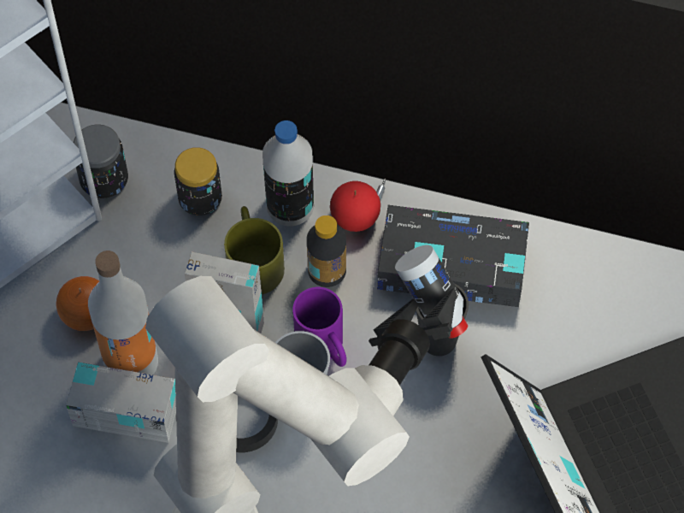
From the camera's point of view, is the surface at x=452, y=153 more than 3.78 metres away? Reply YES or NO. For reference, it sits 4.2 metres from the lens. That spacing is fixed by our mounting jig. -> YES.
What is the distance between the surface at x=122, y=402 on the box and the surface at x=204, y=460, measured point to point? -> Approx. 0.45 metres.
